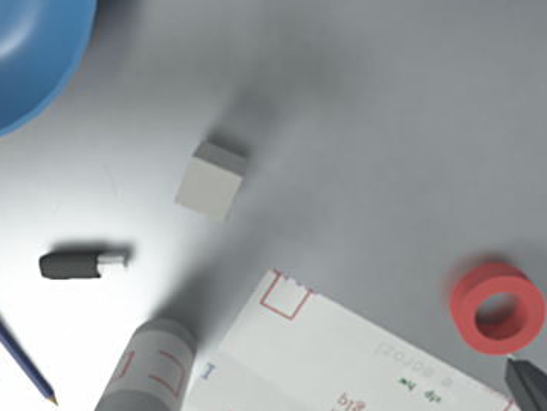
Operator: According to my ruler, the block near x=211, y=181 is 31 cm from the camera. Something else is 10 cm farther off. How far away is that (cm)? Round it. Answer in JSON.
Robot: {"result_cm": 41}
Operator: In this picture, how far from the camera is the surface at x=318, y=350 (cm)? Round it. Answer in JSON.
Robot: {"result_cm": 38}
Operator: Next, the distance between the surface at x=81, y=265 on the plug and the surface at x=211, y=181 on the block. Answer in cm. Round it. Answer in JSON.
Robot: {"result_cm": 10}
